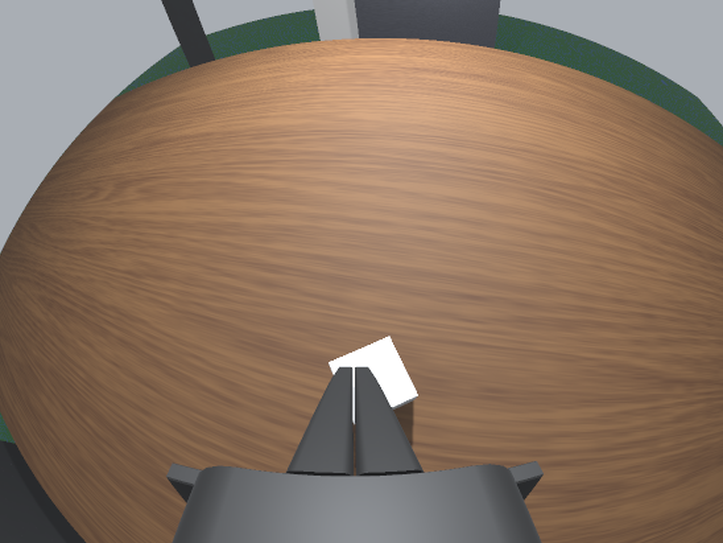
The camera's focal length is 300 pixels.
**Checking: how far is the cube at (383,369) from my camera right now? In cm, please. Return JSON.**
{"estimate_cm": 12.8}

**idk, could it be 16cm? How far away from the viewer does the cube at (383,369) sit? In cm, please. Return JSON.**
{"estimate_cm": 12.8}

